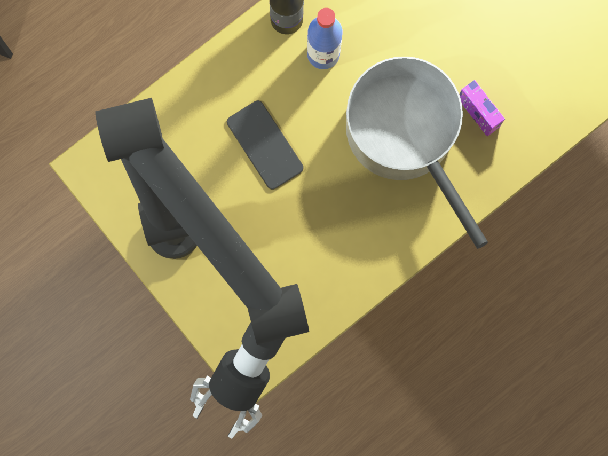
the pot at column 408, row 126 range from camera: 261 cm
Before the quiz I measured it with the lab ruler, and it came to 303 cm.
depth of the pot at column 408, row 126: 303 cm
